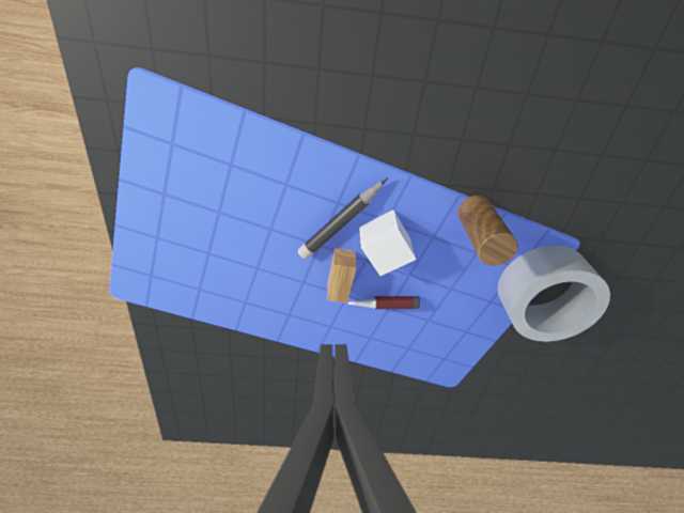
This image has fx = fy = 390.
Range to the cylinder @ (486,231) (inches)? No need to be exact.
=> about 14 inches
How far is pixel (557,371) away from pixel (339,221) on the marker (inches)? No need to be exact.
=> about 16 inches
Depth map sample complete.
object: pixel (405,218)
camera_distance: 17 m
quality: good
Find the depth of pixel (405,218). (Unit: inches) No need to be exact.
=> That 17 m doesn't fit this picture. I'd estimate 17 inches.
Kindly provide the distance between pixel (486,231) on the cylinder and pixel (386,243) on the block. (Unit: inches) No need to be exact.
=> about 4 inches
